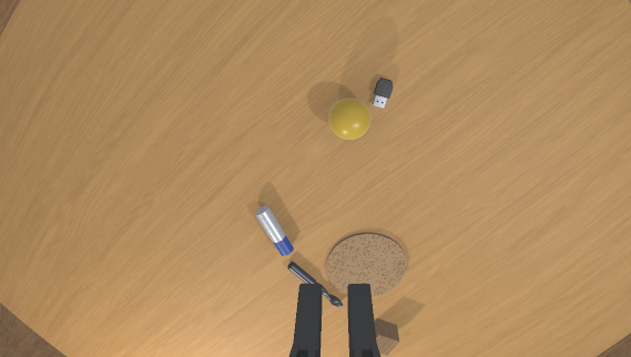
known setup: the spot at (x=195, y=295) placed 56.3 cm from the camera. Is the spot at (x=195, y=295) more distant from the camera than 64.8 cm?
No.

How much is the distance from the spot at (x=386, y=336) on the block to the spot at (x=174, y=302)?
30.8 cm.

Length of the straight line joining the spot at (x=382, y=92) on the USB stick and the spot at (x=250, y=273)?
28.9 cm.

